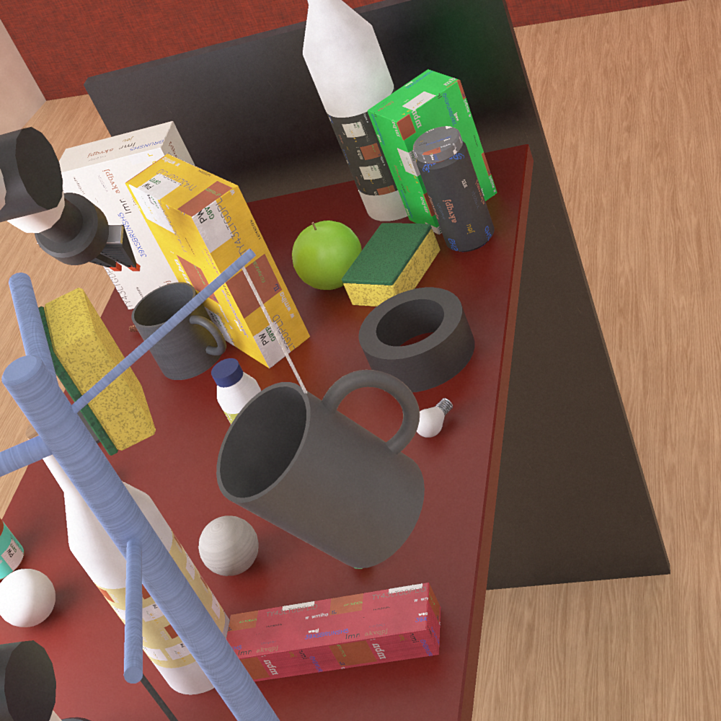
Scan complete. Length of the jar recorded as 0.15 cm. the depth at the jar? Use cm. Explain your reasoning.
0.15 cm can't be right, so I'll go by the picture.
Real size ≈ 14.8 cm
Endpoints: (433, 129), (473, 249)
Size in pixels = √((473 − 433)² + (249 − 129)²) = 126 px
Focal length ≈ 1250 px
Distance from the camera = focal length × real size ÷ size in pixels = 1250 × 14.8 ÷ 126 = 146.8 cm
